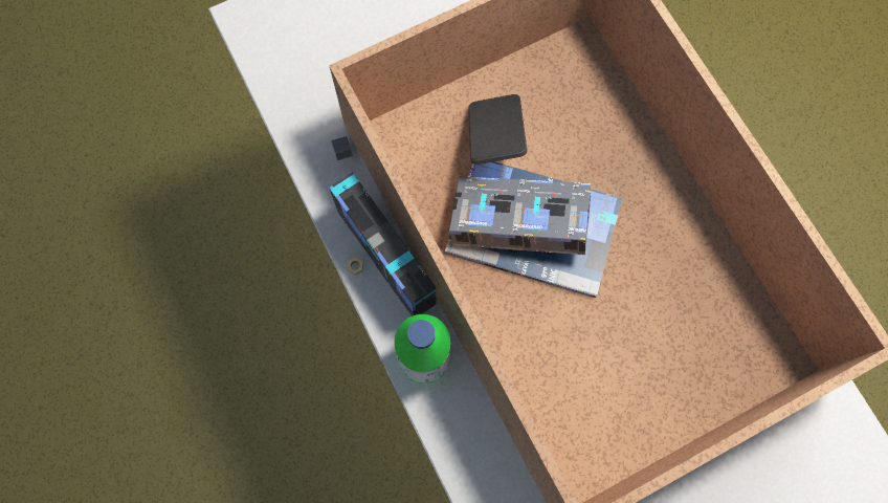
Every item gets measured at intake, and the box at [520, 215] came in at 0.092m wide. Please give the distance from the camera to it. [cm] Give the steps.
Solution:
Physical span: about 9.2 cm (given)
Edges: (517, 249), (522, 179)
Apparent span = sqrt((522 - 517)^2 + (249 - 179)^2) = 70 px
Focal length: about 840 px
Depth = focal length * physical span / apparent span = 840 * 9.2 / 70 = 110.4 cm
